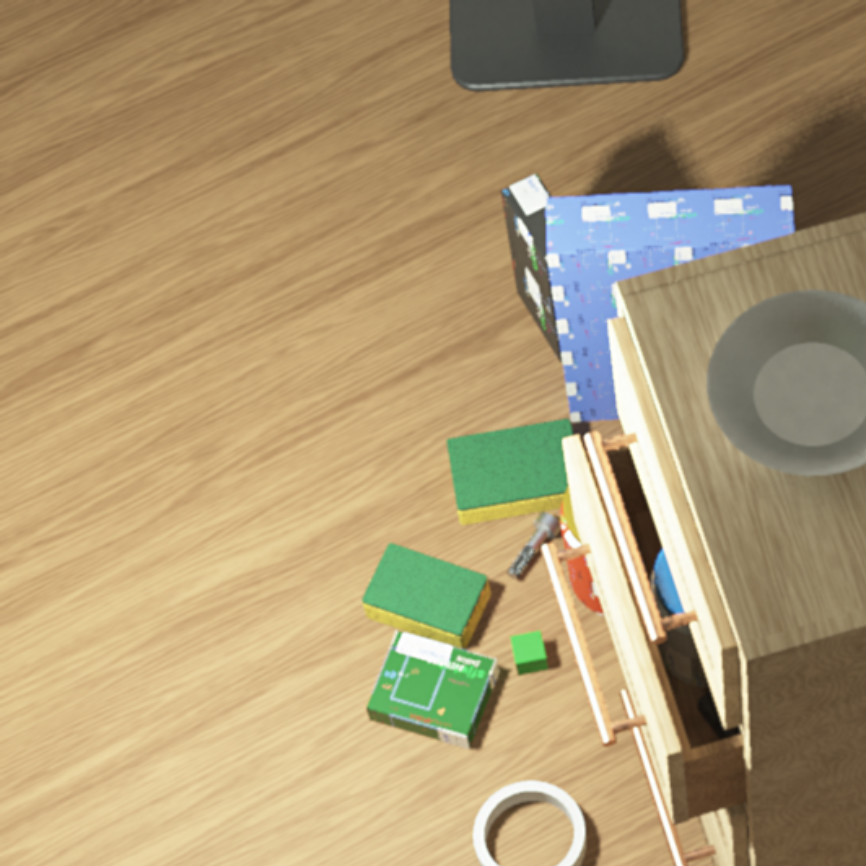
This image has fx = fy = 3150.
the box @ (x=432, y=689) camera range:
2.66 m
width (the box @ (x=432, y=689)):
0.09 m
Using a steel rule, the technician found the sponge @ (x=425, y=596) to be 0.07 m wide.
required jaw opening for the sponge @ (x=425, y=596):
0.07 m
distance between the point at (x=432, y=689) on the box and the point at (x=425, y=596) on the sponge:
0.09 m
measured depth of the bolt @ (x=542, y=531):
2.83 m
